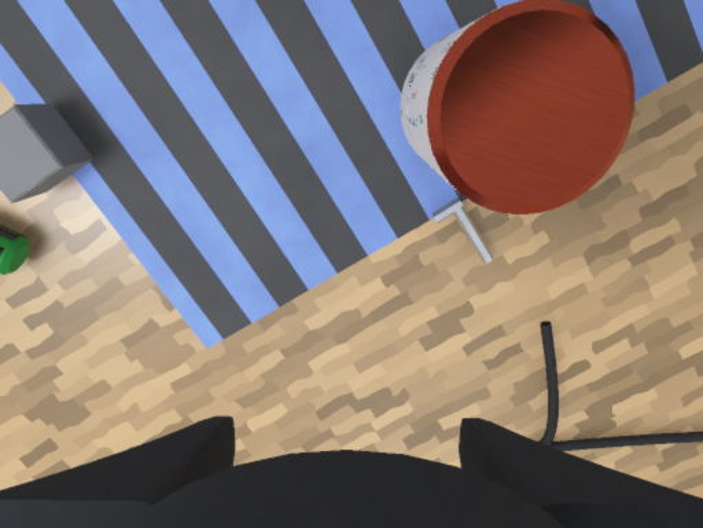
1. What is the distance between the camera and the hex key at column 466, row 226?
Approximately 30.4cm.
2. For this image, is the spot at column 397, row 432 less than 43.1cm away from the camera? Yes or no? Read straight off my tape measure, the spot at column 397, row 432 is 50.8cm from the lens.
no
